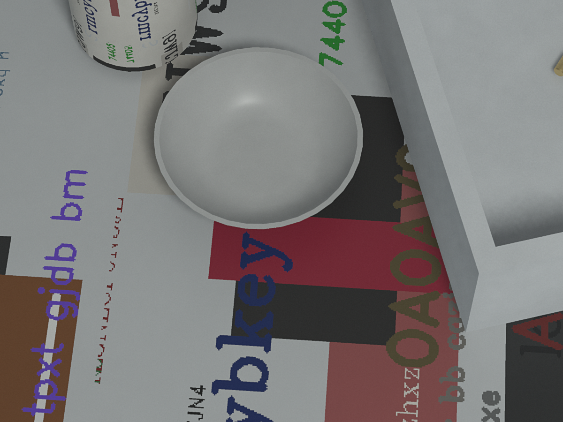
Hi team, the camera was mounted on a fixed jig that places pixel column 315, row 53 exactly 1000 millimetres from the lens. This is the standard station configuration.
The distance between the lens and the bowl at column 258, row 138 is 970 millimetres.
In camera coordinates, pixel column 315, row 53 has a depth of 1000 millimetres.
